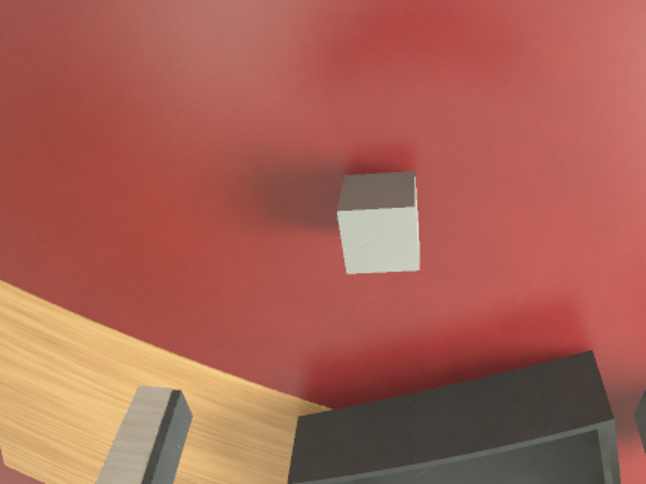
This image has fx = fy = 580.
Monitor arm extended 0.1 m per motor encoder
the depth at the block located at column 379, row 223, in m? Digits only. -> 0.21
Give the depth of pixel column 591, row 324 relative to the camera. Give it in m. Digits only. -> 0.26
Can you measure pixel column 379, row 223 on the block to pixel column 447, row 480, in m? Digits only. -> 0.214
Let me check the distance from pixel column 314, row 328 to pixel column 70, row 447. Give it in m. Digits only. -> 0.236
